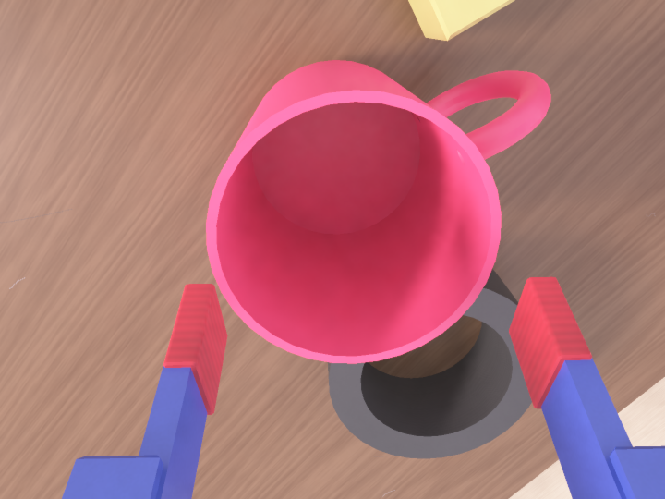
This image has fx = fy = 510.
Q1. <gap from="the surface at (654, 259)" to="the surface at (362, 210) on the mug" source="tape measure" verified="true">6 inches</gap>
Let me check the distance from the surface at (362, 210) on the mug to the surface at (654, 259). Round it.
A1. 6 inches

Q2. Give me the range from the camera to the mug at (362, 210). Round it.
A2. 9 inches from the camera.

